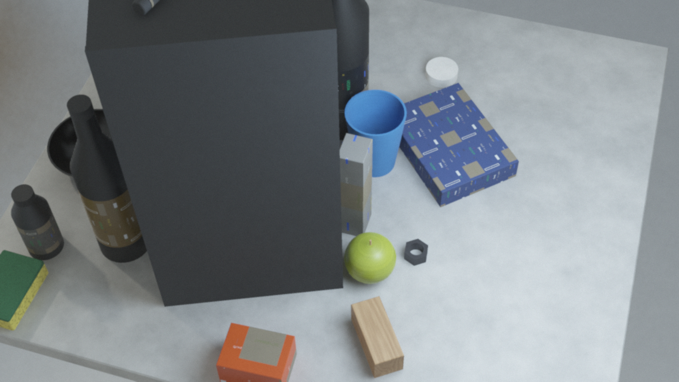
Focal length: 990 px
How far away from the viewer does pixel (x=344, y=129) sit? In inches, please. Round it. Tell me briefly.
Approximately 61 in.

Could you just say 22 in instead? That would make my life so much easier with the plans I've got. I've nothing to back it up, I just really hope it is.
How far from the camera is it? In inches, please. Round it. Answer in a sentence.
I'd say 61 in.

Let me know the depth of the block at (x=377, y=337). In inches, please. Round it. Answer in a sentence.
The camera is 51 in from the block at (x=377, y=337).

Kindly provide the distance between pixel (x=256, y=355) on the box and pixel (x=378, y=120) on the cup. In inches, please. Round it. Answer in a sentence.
They're about 17 in apart.

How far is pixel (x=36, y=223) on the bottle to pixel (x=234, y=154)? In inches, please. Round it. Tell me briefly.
15 in

